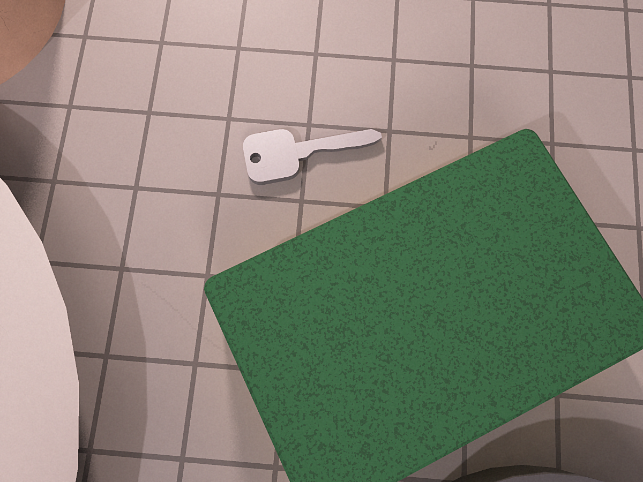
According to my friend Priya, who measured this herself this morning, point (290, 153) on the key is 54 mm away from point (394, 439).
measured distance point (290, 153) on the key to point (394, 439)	54 mm
